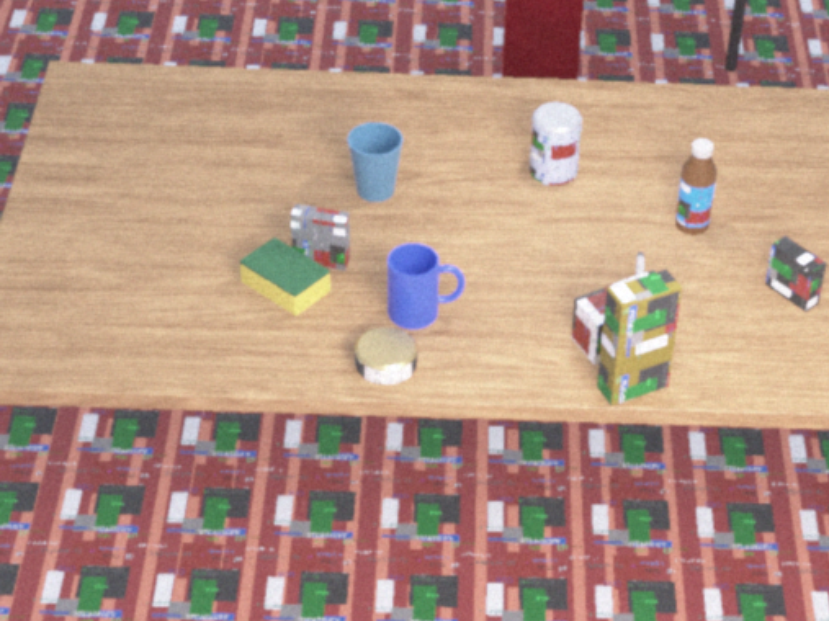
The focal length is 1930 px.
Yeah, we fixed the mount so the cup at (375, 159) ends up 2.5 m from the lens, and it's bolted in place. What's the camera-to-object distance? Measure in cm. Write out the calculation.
Depth = 250.0 cm (from the question)
So the depth is 250.0 cm.
